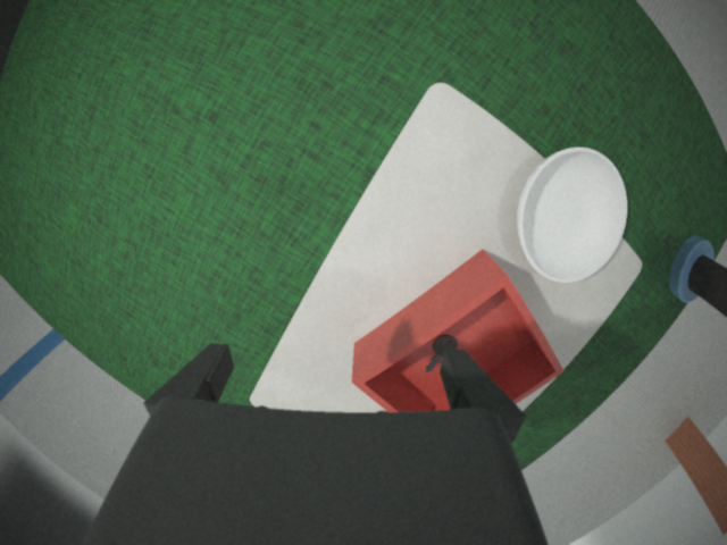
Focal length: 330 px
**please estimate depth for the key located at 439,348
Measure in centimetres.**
Approximately 32 cm.

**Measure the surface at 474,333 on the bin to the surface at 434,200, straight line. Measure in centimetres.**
Approximately 14 cm.

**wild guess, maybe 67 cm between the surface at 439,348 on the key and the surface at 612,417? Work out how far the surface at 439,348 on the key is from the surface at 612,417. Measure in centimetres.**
Approximately 206 cm.

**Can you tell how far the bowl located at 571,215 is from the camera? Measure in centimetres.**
Approximately 26 cm.

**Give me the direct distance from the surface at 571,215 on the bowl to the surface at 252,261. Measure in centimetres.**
Approximately 31 cm.

